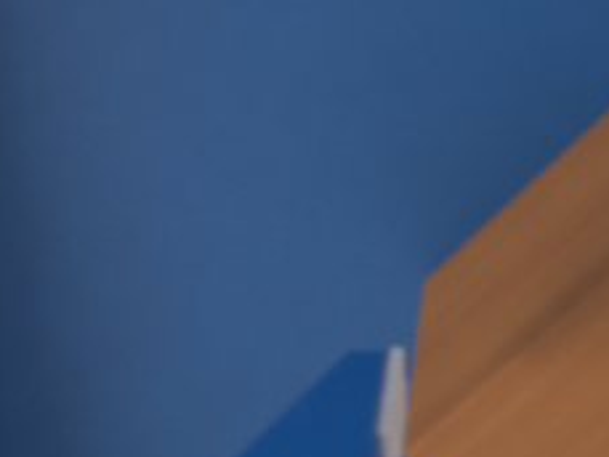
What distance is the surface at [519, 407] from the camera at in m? Roughly 0.138 m
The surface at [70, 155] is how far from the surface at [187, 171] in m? Roughly 0.018 m
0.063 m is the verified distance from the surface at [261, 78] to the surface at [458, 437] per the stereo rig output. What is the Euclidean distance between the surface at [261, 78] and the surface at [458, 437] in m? 0.063 m
